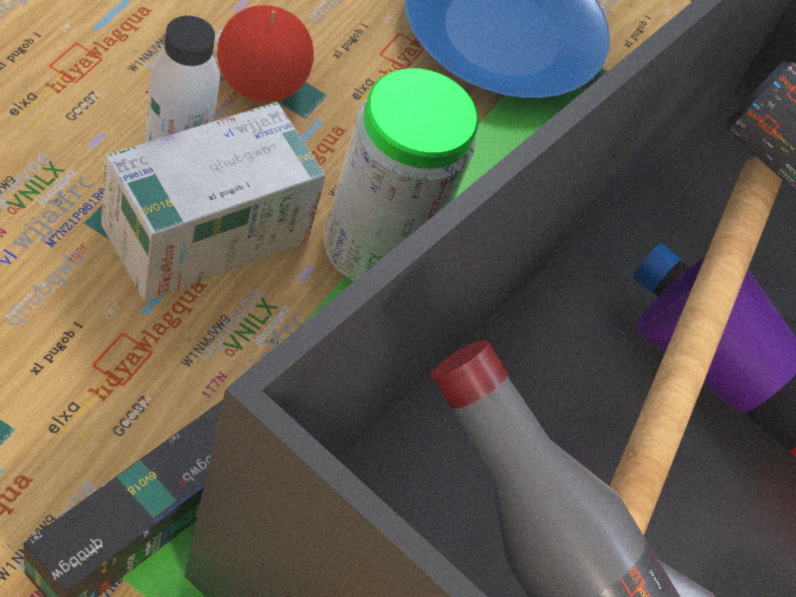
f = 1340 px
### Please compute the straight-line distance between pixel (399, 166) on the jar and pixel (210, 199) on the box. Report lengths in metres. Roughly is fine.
0.12

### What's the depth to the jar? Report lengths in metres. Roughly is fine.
0.79

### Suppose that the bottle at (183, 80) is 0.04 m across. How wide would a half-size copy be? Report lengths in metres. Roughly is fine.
0.02

